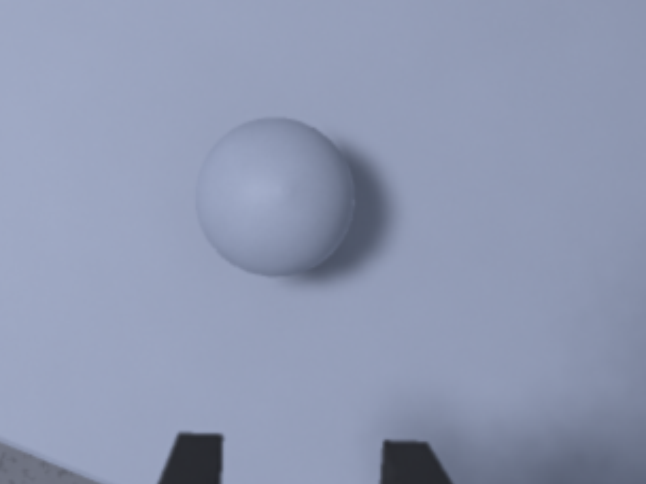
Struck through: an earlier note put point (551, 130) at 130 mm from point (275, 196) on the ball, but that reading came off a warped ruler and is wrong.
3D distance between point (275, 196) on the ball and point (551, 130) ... 113 mm
